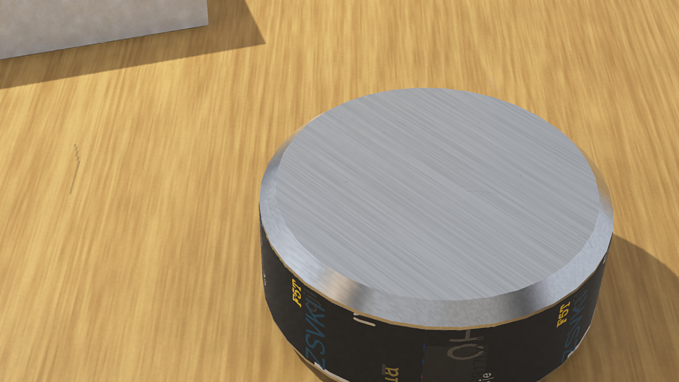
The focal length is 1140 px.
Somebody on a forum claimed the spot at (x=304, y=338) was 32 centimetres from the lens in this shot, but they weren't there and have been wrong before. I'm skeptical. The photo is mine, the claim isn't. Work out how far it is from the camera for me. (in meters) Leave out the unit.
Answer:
0.265
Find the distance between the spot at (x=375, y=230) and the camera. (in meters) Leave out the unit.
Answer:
0.259
